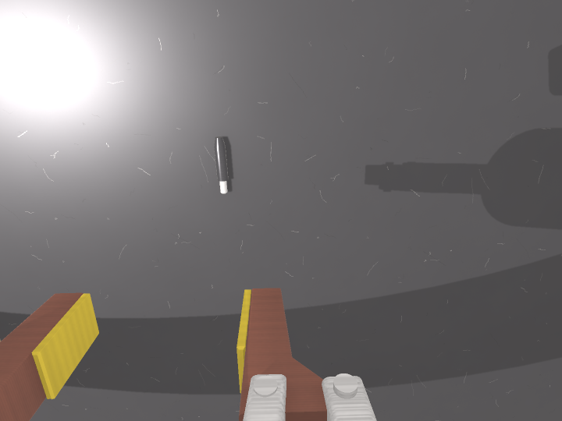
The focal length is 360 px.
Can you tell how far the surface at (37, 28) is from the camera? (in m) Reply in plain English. Looks like 0.242 m.
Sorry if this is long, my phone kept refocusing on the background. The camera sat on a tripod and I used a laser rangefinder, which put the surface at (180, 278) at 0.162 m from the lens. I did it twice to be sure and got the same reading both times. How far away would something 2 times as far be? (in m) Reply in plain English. Going by the figure you gave, it's 0.324 m.
